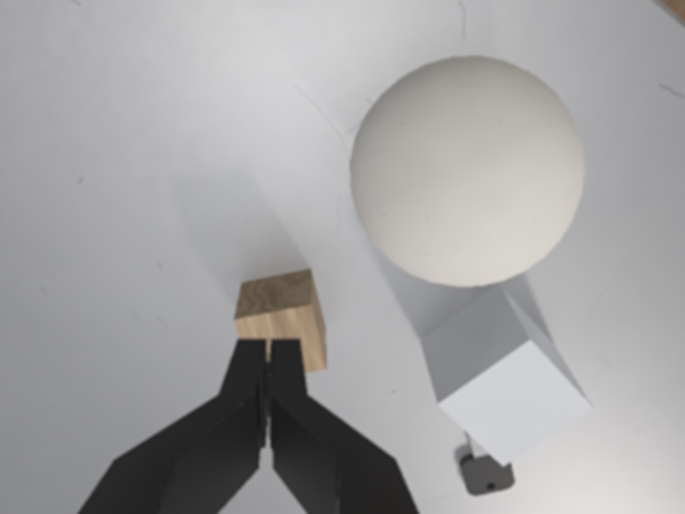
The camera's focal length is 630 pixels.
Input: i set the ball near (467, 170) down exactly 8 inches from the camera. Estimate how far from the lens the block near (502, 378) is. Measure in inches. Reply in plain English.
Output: The camera sees the block near (502, 378) at a depth of 11 inches.
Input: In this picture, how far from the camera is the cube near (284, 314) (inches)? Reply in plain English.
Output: The camera is separated from the cube near (284, 314) by 11 inches.
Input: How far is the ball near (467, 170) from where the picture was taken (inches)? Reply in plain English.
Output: The ball near (467, 170) has a depth from the camera of 8 inches.
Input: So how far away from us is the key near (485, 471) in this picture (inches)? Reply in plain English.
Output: The distance between the lens and the key near (485, 471) is 14 inches.
